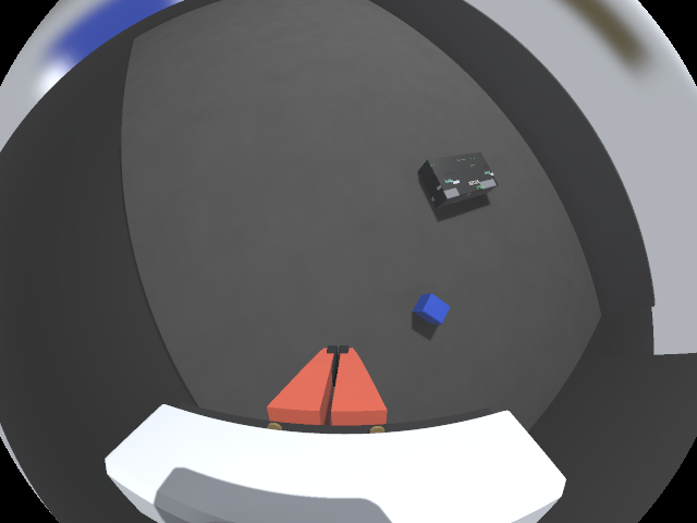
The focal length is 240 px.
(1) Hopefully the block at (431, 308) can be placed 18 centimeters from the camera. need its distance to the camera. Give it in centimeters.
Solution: Roughly 27.7 centimeters.
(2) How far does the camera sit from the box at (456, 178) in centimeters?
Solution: Roughly 31.7 centimeters.
